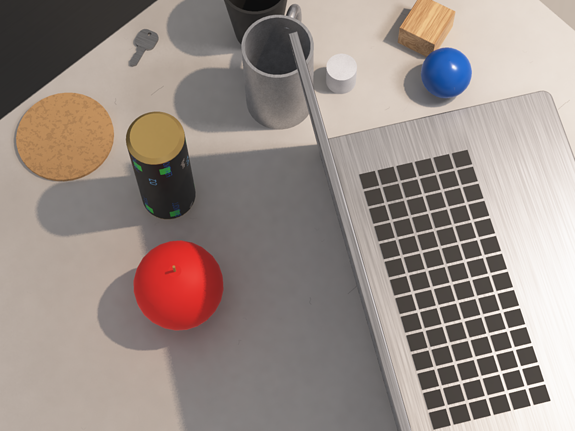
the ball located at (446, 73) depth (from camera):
1.3 m.
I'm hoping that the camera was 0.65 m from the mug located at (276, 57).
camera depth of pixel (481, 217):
1.27 m.
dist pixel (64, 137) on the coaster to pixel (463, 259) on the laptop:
0.42 m.
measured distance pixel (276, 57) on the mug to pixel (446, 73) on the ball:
0.17 m.
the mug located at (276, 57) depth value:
1.33 m.
